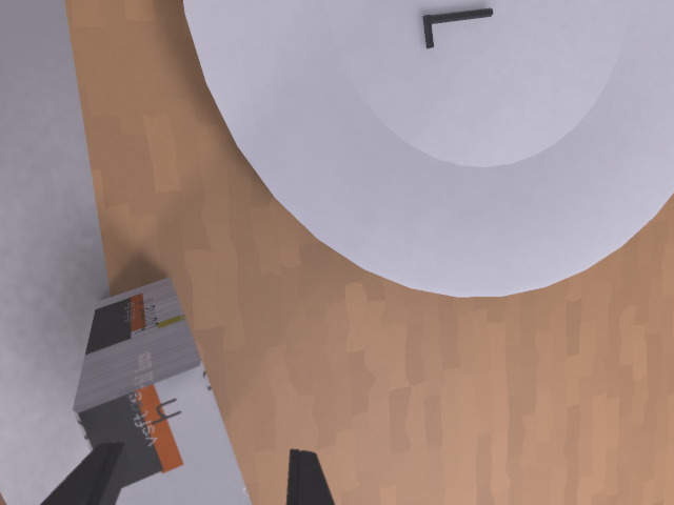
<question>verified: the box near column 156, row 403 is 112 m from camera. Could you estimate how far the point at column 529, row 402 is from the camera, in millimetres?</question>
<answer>Looks like 275 mm.</answer>
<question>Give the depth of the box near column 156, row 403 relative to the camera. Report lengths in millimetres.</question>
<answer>It looks closer to 112 mm, so I'd double-check that 112 m.</answer>
